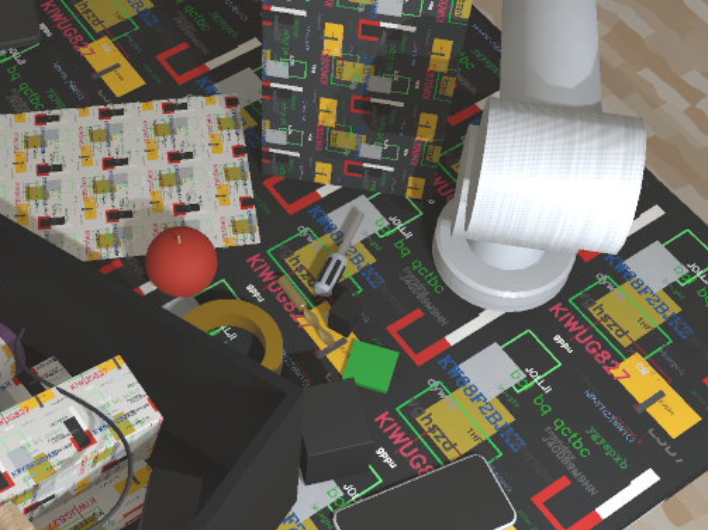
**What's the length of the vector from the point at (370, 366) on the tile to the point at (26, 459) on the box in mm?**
385 millimeters

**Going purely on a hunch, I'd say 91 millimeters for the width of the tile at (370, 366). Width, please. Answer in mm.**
45 millimeters

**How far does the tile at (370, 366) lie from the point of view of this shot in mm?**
1125 millimeters

